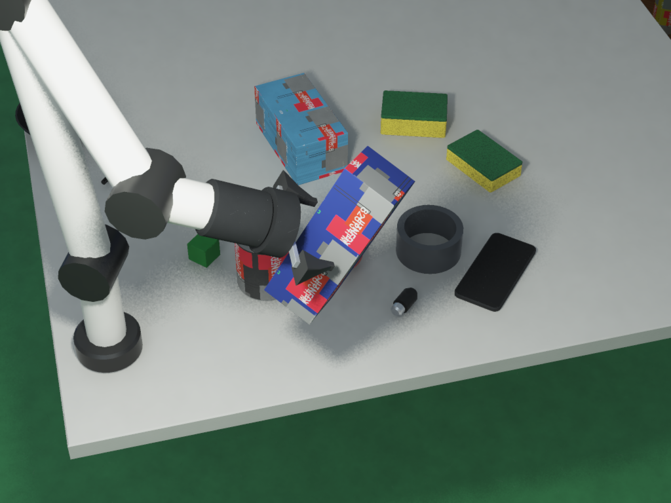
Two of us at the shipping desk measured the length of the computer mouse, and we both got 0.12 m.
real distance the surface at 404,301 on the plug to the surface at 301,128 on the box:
0.35 m.
